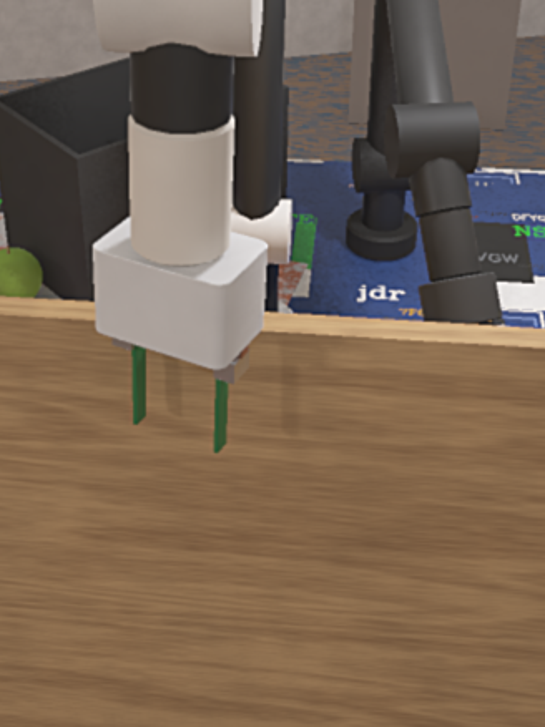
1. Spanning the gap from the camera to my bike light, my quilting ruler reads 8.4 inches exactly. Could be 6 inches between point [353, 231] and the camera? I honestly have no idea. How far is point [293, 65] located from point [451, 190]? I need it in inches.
124.5
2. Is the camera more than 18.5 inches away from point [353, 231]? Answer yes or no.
Yes.
